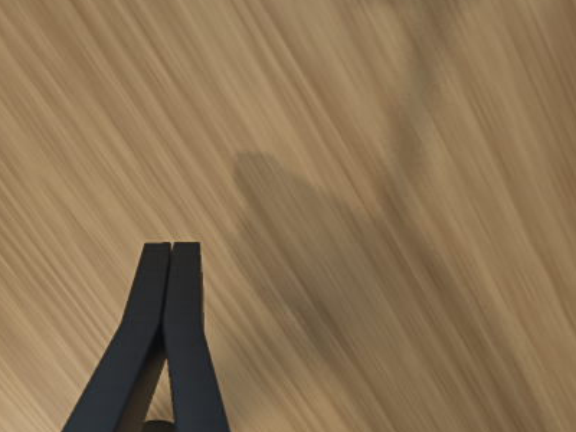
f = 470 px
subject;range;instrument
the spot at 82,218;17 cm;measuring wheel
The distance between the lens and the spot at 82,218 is 17 cm.
